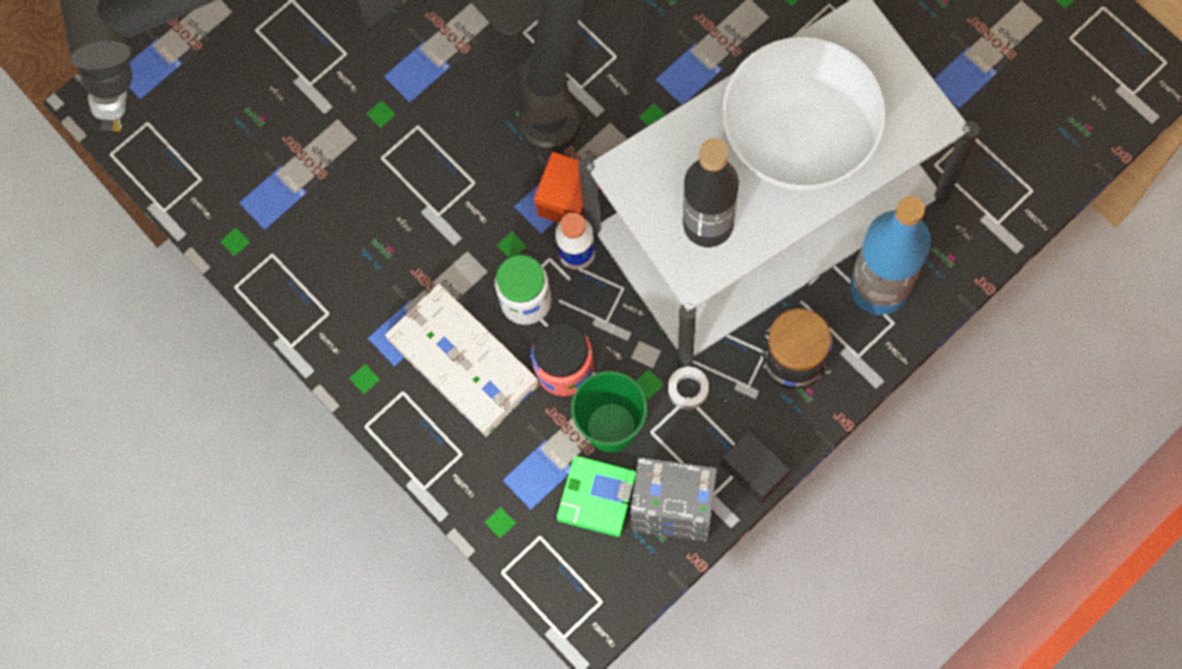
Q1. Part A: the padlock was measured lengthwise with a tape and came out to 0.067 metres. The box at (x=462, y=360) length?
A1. 0.2 metres

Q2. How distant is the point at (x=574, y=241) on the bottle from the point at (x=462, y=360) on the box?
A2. 0.2 metres

